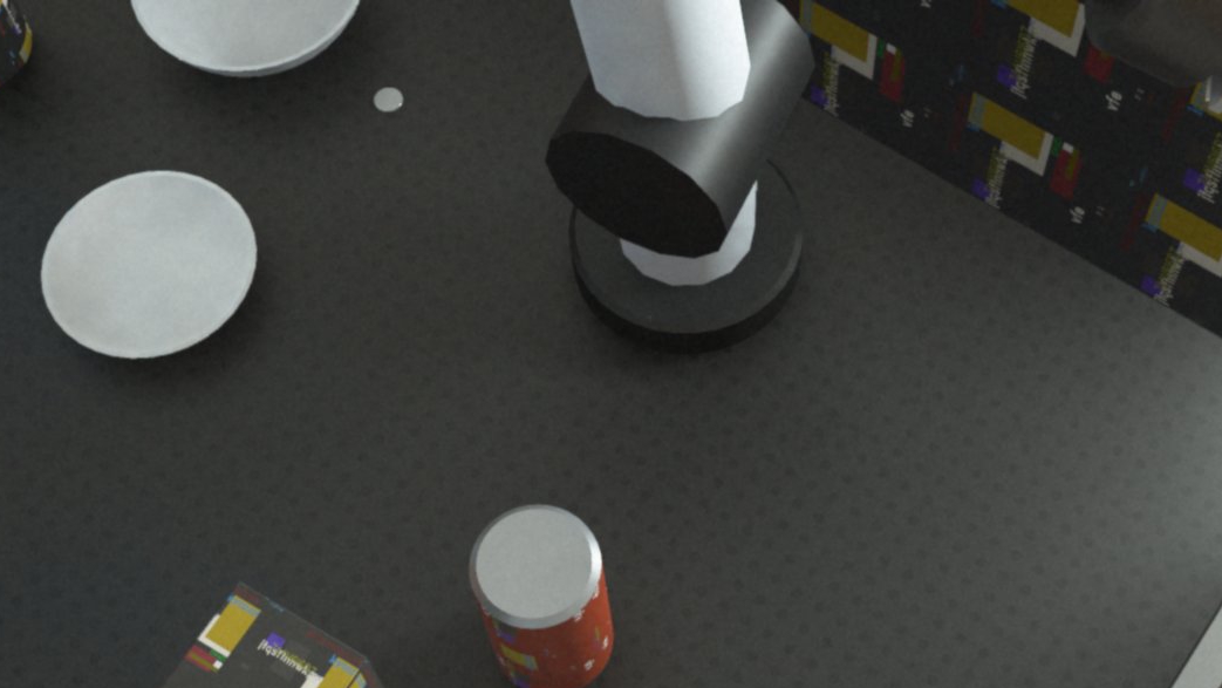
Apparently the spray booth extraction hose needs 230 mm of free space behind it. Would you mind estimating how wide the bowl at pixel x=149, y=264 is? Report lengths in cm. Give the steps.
Depth ≈ 115.4 cm
Opposite edges: (51, 313), (246, 216)
Apparent size = √((246 − 51)² + (313 − 216)²) = 218 px
Focal length ≈ 1950 px
True size = depth × apparent size / focal length = 115.4 × 218 / 1950 = 12.9 cm
